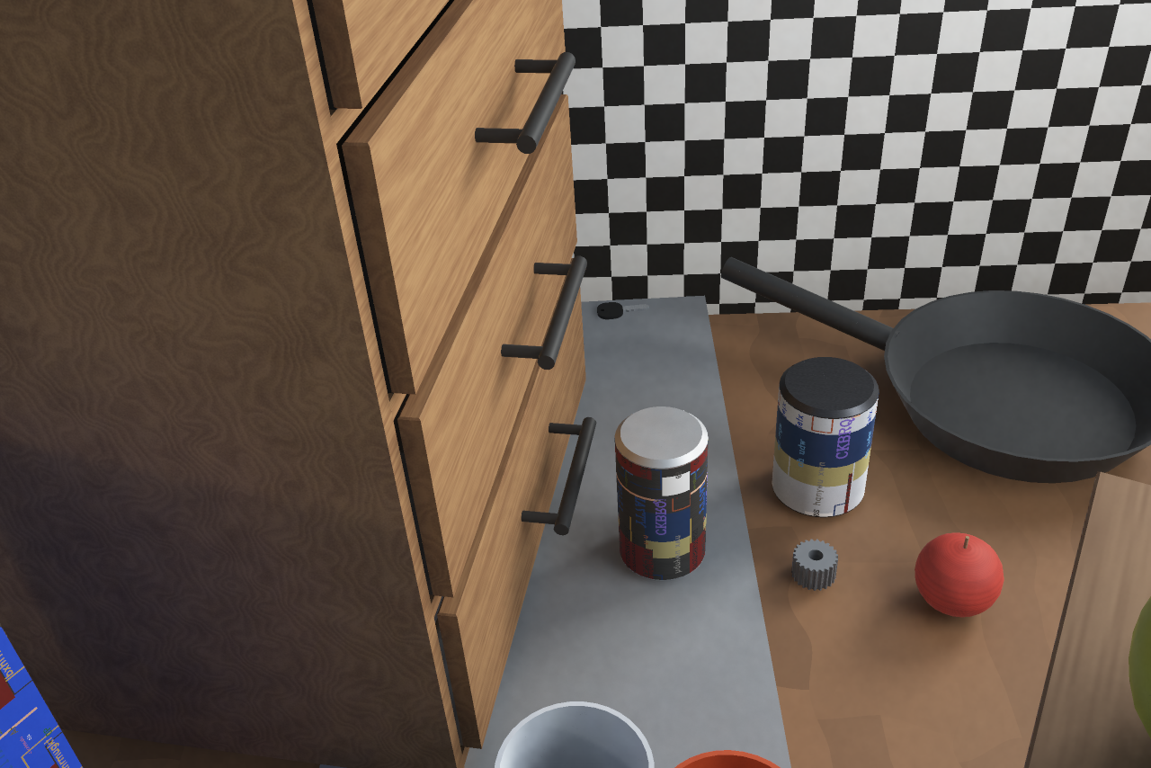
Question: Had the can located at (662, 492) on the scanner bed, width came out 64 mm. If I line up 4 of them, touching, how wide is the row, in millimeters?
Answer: 256 mm

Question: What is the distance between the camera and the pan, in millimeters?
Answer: 996 mm

